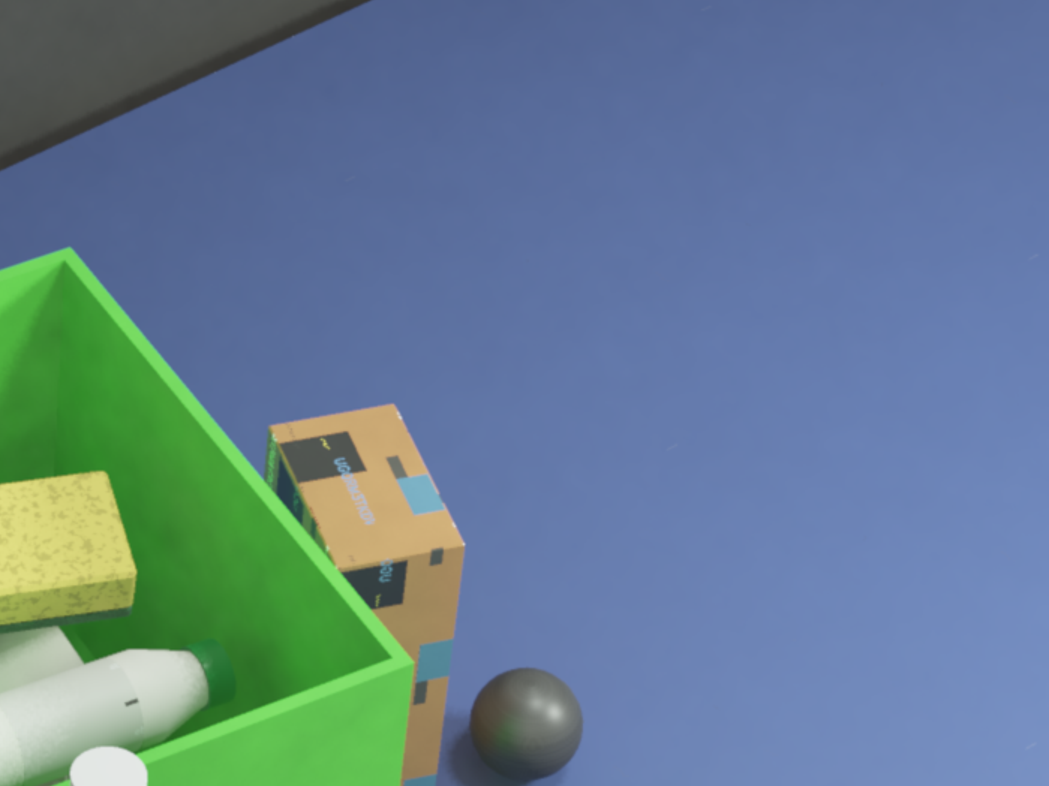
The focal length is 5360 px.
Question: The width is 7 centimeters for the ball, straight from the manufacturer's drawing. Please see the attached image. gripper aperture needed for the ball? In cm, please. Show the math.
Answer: True size = 7.0 cm (from the question)
No estimate is needed, so the answer is 7.0 cm.
